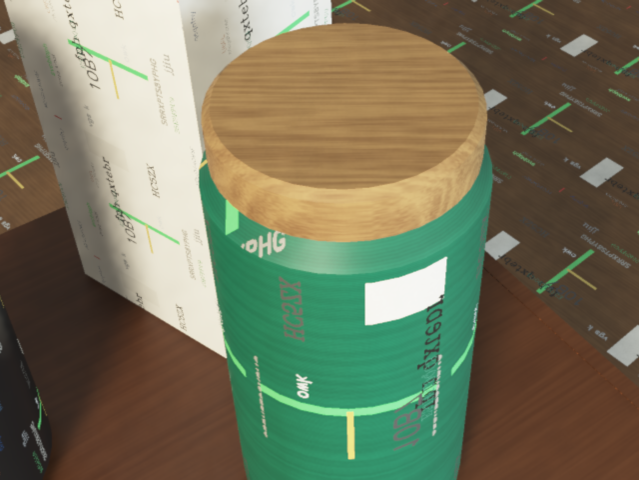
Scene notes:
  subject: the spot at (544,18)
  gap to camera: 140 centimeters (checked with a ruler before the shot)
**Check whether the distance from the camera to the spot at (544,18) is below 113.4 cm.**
no

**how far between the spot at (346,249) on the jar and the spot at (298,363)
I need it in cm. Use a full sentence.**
Measured in 3D, the distance from the spot at (346,249) on the jar to the spot at (298,363) is 4 cm.

